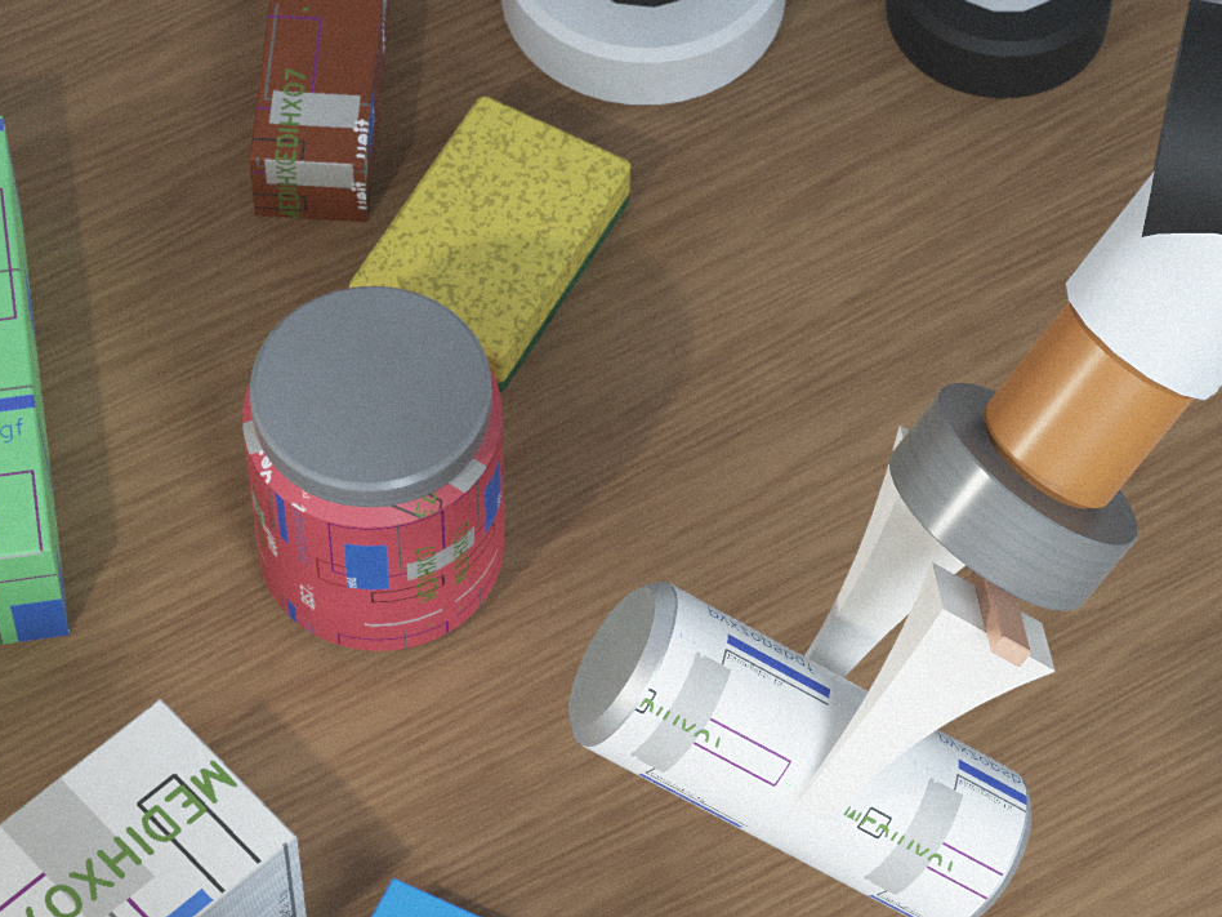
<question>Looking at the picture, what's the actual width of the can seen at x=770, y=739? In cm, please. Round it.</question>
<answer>5 cm</answer>
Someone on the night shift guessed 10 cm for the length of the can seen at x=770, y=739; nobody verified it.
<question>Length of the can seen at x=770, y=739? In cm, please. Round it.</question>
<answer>14 cm</answer>
